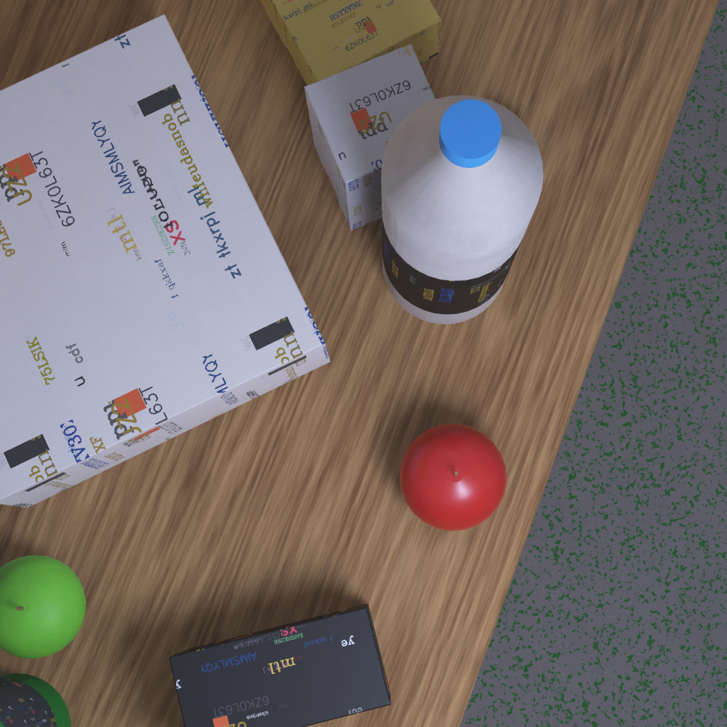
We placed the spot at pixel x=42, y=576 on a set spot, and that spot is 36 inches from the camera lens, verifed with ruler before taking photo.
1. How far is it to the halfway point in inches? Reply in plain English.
That comes to 18 inches.
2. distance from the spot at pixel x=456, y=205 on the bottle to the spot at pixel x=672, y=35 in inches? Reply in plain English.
It comes to 14.6 inches.
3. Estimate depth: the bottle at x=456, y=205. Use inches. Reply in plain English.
28.7 inches from the camera.
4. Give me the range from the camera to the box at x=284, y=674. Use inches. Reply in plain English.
That's 35 inches.
